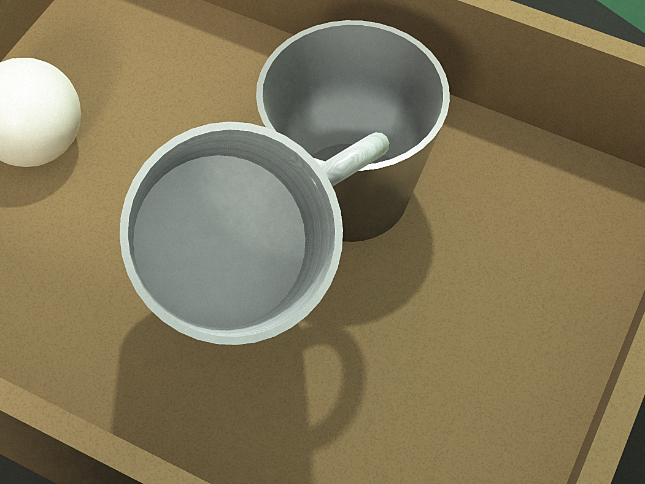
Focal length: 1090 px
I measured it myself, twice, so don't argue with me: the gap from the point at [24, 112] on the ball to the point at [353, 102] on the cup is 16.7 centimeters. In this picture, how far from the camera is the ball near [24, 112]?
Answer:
about 54.5 centimeters
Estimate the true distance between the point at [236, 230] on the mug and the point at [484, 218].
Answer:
about 14.5 centimeters
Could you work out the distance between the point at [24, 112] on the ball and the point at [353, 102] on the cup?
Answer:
16.7 centimeters
